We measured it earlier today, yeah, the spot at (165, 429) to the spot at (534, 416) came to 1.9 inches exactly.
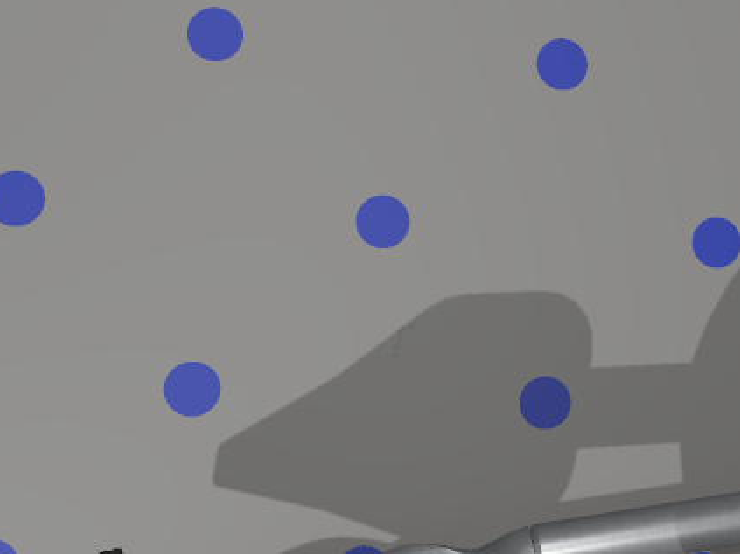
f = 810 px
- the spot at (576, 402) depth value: 4.2 inches
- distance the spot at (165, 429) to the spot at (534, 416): 1.9 inches
